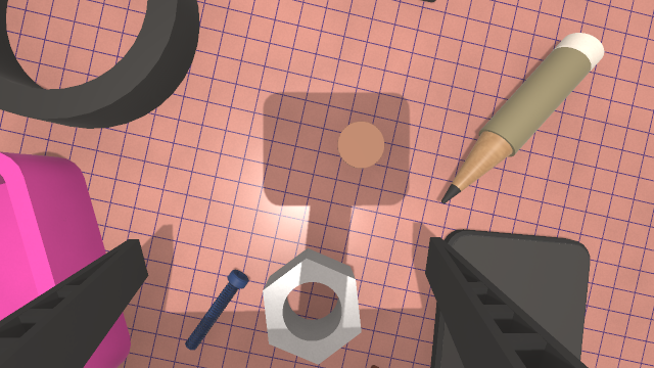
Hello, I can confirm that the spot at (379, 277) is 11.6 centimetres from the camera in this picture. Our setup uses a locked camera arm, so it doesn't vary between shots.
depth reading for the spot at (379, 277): 11.6 centimetres
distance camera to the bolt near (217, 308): 10.9 centimetres
